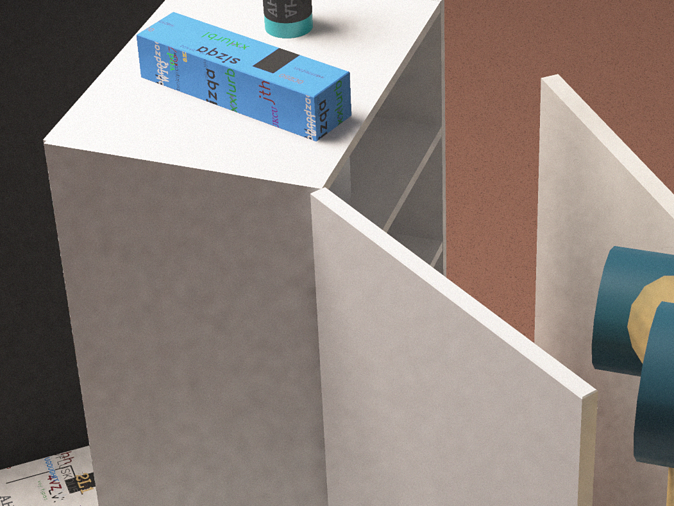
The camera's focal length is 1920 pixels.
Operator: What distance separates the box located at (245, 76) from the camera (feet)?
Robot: 5 ft
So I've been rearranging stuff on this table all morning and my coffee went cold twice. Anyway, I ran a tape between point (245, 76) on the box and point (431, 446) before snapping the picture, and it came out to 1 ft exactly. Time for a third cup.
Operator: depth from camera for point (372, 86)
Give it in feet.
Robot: 4.8 ft
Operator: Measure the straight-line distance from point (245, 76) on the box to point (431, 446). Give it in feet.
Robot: 1 ft
